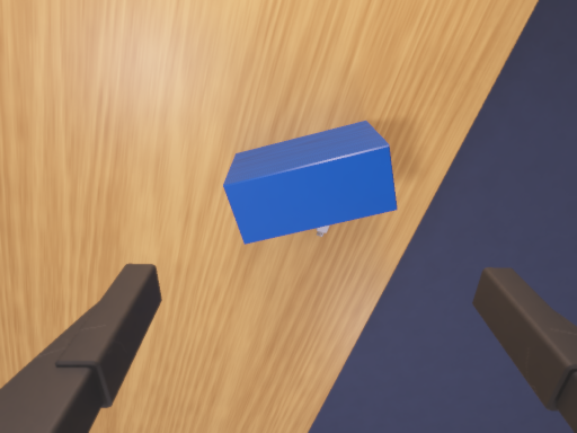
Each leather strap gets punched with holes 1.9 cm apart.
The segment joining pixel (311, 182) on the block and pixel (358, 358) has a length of 138.3 cm.
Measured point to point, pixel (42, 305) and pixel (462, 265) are 125.8 cm apart.
